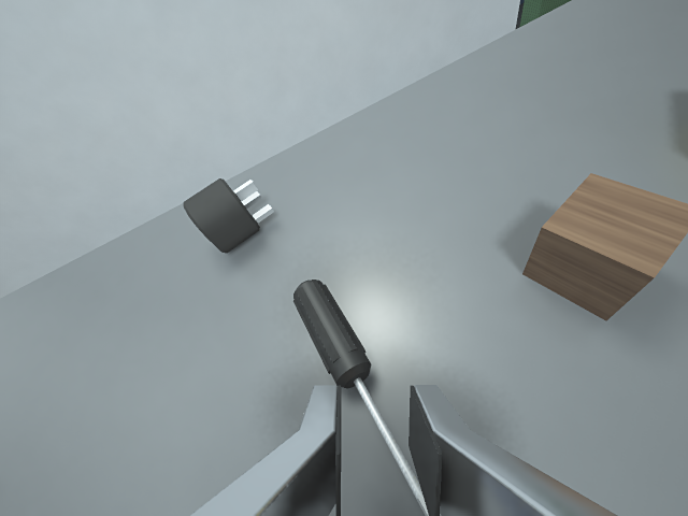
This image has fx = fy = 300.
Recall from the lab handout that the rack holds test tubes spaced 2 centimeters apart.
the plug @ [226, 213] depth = 20 centimeters.
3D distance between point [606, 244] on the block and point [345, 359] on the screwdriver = 12 centimeters.
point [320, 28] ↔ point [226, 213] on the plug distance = 44 centimeters.
